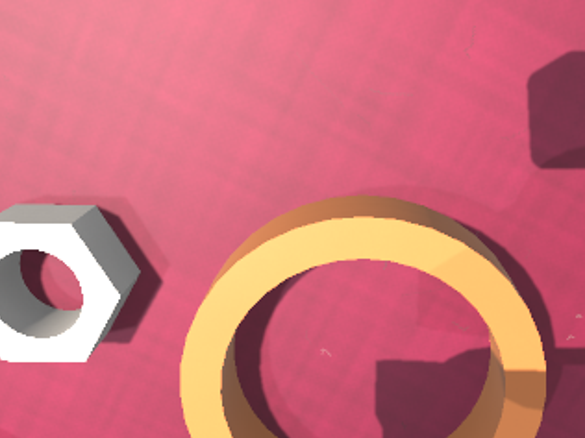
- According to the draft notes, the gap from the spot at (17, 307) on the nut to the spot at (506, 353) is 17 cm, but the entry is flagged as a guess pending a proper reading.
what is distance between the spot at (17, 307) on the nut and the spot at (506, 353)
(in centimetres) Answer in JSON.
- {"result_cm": 13.4}
